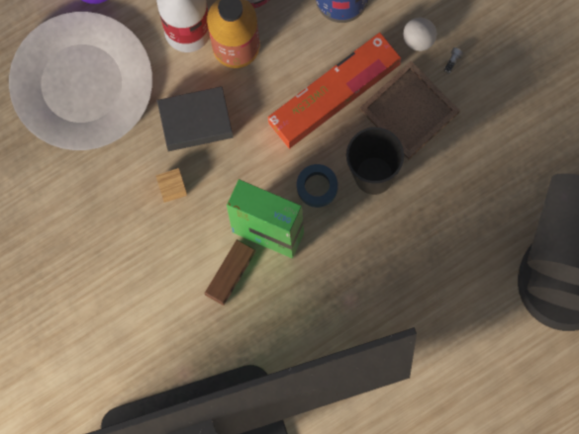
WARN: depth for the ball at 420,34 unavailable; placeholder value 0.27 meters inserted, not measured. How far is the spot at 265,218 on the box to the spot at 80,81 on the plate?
0.36 meters
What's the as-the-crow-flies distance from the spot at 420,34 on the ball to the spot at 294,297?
0.37 meters
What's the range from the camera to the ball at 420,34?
3.4 meters
